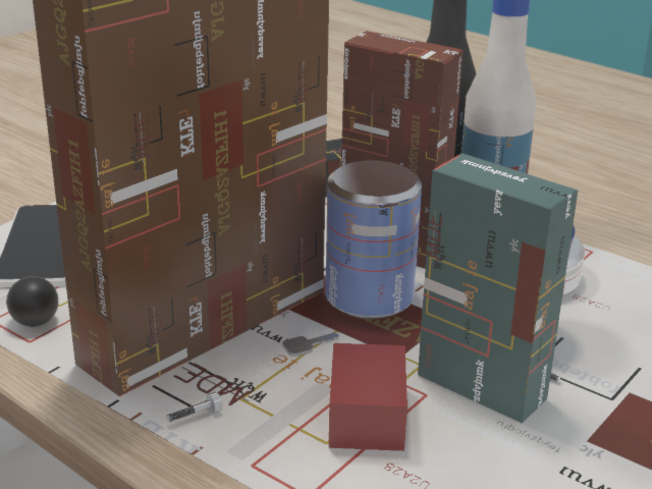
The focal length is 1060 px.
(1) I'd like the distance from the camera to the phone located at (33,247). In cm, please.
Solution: Seen from the camera, the phone located at (33,247) lies at a depth of 93.2 centimetres.
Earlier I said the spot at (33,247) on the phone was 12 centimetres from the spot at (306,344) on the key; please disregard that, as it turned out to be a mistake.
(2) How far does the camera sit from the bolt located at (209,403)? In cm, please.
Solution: The bolt located at (209,403) is at a depth of 73.9 centimetres.
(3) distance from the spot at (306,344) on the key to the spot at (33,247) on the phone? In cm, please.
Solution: Going straight from the spot at (306,344) on the key to the spot at (33,247) on the phone covers 27.9 centimetres.
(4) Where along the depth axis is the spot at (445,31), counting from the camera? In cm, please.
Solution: The spot at (445,31) has a depth from the camera of 91.8 centimetres.
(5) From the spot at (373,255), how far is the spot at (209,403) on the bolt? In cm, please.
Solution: A string stretched from the spot at (209,403) on the bolt to the spot at (373,255) would measure 17.8 centimetres.
